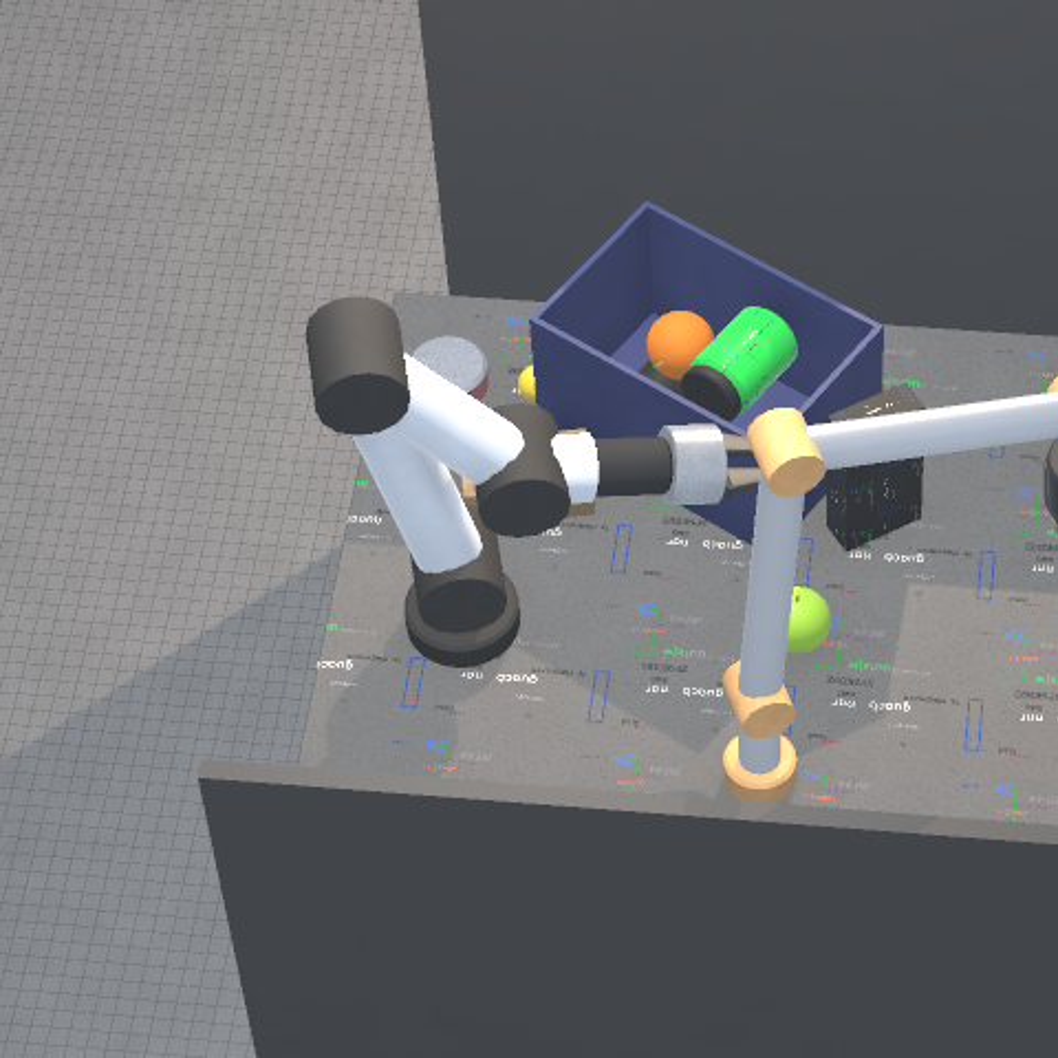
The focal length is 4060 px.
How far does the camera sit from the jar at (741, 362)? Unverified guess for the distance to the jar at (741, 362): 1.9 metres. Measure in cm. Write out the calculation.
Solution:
Real span ≈ 12.3 cm
Opposite edges: (699, 404), (783, 320)
Span in the image = √((783 − 699)² + (404 − 320)²) = 119 px
Distance = focal length × real span ÷ span in the image = 4060 × 12.3 ÷ 119 = 419.6 cm
